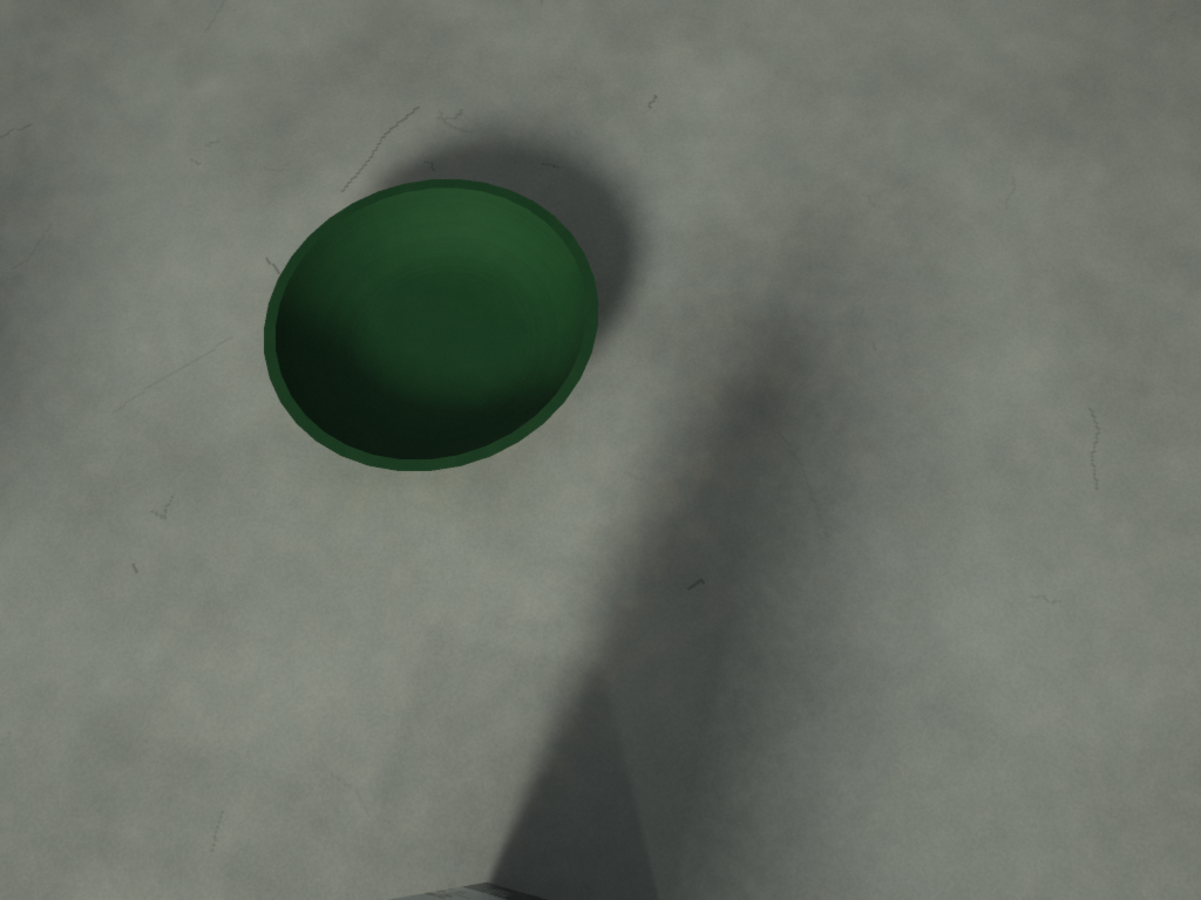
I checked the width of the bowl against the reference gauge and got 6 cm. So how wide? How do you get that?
True span ≈ 6.0 cm (as stated)
So the width is 6.0 cm.
